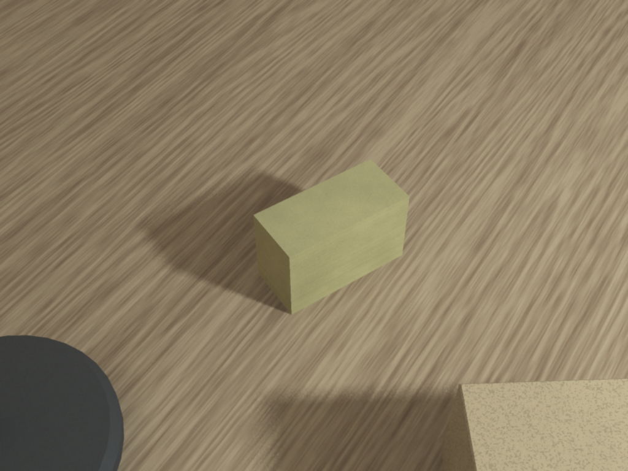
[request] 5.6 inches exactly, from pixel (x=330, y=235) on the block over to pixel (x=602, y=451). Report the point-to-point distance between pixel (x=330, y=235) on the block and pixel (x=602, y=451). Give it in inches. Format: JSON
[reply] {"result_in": 5.6}
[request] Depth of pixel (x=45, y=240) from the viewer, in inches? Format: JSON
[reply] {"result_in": 16.2}
